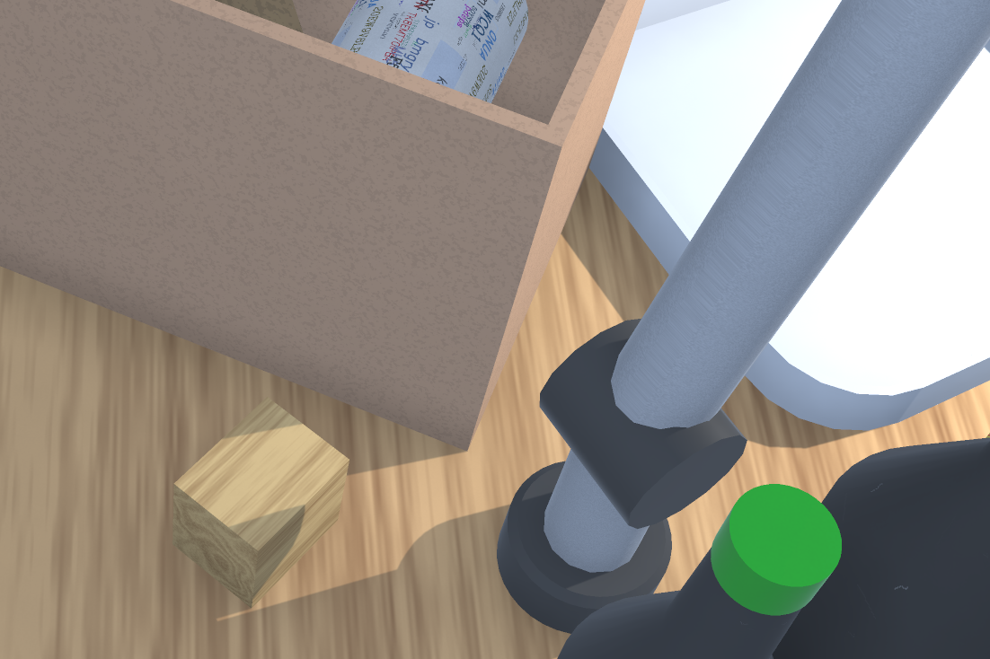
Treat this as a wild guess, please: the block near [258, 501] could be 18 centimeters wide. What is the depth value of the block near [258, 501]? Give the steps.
True size ≈ 8.0 cm
Edges: (196, 563), (319, 436)
Size in pixels = √((319 - 196)² + (563 - 436)²) = 177 px
Focal length ≈ 1620 px
Distance from the camera = focal length · true size / size in pixels = 1620 · 8.0 / 177 = 73.2 cm
